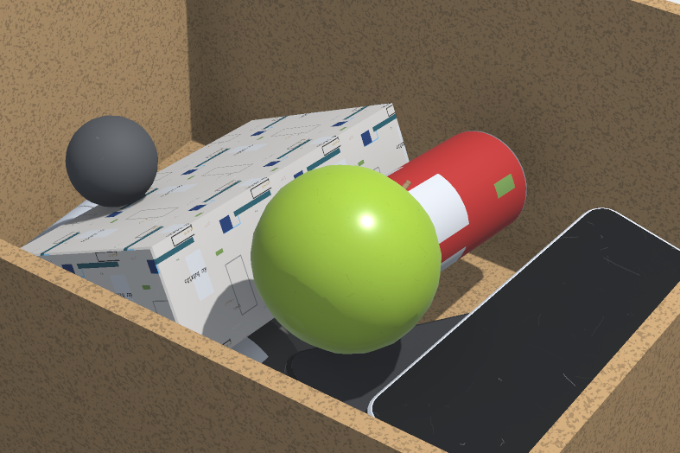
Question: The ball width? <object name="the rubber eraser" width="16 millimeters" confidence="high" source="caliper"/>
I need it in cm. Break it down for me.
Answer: Distance from the camera ≈ 75.9 cm
Edges: (66, 161), (157, 161)
Apparent size = 157 − 66 = 91 px
Focal length ≈ 1640 px
Physical size = distance from the camera × apparent size ÷ focal length = 75.9 × 91 ÷ 1640 = 4.2 cm
